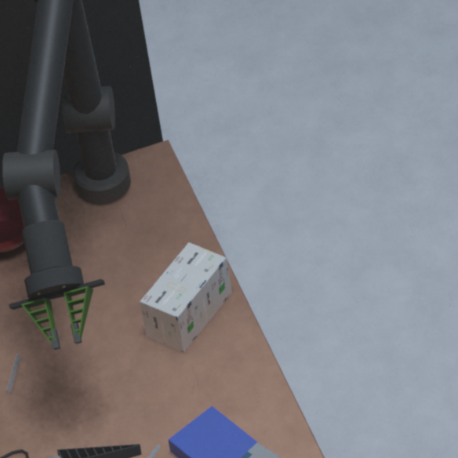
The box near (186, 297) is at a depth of 3.94 m.
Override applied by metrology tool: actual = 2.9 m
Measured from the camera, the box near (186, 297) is 2.9 m away.
